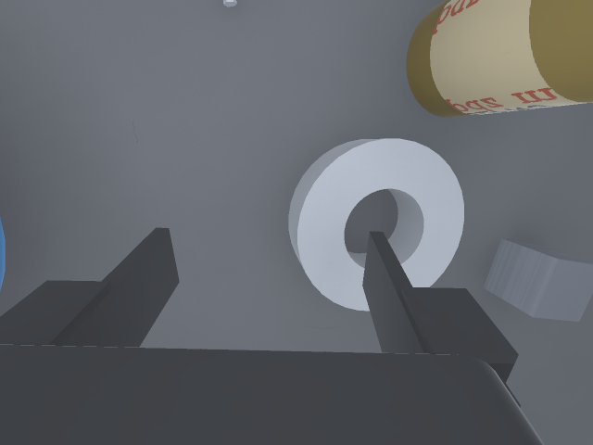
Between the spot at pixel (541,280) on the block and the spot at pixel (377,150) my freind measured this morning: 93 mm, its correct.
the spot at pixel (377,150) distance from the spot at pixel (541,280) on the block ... 93 mm
